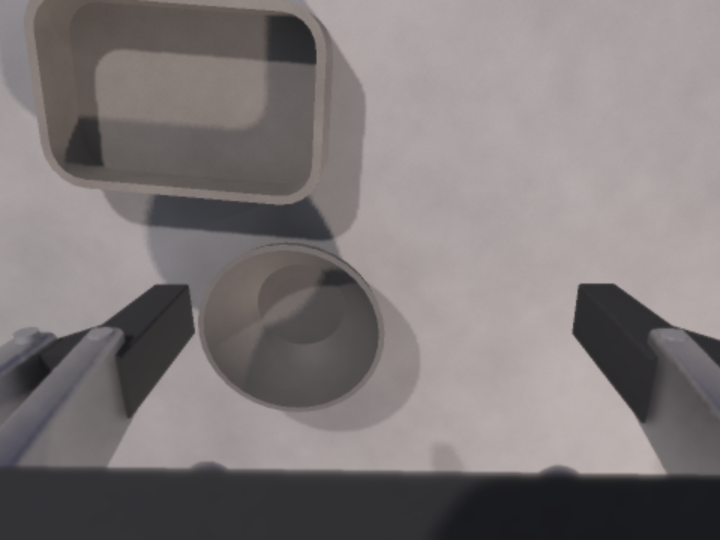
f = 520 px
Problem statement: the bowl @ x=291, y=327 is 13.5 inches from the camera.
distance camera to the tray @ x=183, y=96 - 11.6 inches
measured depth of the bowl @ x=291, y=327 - 13.5 inches
